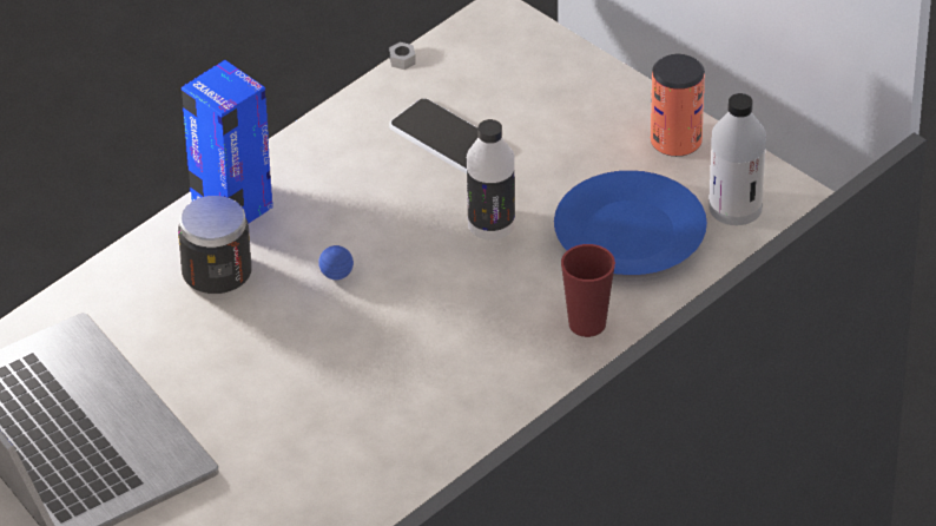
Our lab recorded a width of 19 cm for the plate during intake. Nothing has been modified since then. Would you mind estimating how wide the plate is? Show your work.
Actual span ≈ 19.0 cm (as stated)
No estimate is needed, so the answer is 19.0 cm.
